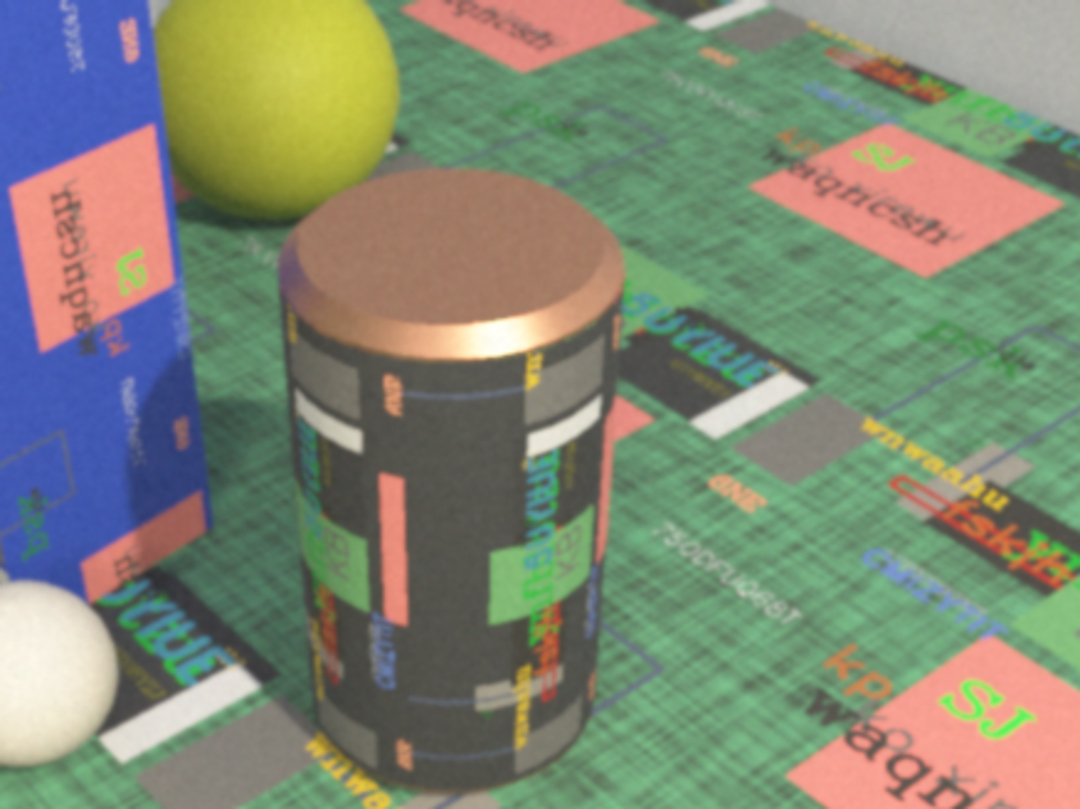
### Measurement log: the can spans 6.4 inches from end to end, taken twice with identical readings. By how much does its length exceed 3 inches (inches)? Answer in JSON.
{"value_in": 3.4}

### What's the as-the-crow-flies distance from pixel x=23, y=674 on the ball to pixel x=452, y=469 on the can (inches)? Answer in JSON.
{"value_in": 5.3}

